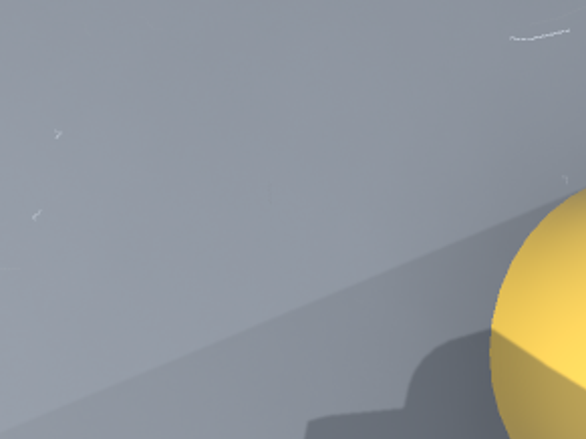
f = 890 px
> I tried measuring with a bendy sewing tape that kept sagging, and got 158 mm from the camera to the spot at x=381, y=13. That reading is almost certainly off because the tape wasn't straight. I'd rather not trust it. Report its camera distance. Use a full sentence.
The spot at x=381, y=13 is at a depth of 205 mm.
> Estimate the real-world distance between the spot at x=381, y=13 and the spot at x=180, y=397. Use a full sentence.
Measured point to point, the spot at x=381, y=13 and the spot at x=180, y=397 are 97 mm apart.
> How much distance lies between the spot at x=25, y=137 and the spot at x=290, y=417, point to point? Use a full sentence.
The Euclidean distance from the spot at x=25, y=137 to the spot at x=290, y=417 measures 84 mm.
